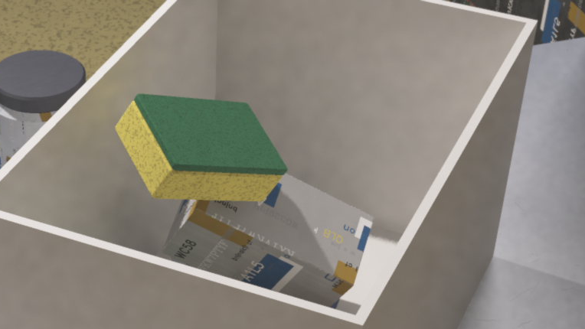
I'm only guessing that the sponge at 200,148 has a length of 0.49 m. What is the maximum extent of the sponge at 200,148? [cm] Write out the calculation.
Distance: about 97.3 cm
Edges: (123, 143), (280, 157)
Apparent span = sqrt((280 - 123)^2 + (157 - 143)^2) = 158 px
Focal length: about 1430 px
True span = distance * apparent span / focal length = 97.3 * 158 / 1430 = 10.8 cm
